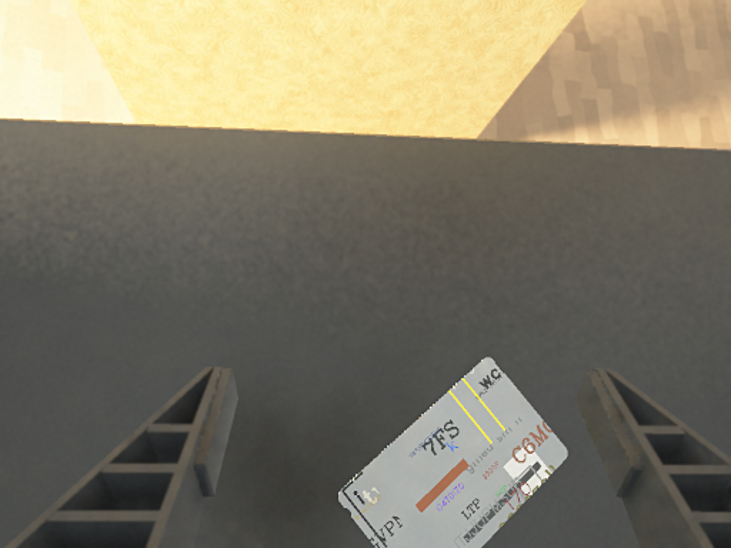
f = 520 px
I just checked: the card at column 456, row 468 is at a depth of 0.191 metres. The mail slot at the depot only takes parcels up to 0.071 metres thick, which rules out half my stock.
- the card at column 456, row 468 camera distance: 0.191 metres
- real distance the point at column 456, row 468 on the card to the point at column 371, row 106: 0.715 metres
